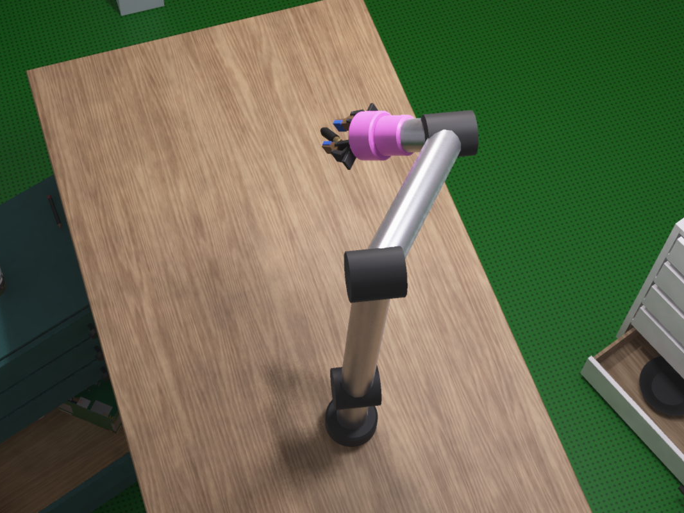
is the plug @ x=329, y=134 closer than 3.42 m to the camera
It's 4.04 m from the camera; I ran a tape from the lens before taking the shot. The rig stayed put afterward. No.
